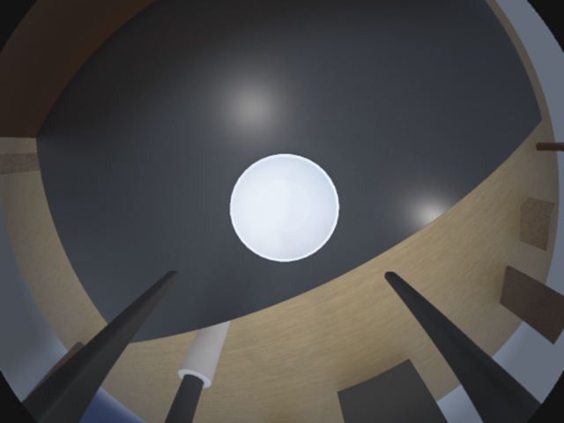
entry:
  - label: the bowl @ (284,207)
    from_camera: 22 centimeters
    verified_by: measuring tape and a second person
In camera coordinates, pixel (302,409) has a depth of 102.4 centimeters.
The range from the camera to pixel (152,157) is 21 centimeters.
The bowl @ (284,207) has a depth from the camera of 22 centimeters.
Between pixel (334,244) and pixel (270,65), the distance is 22.7 centimeters.
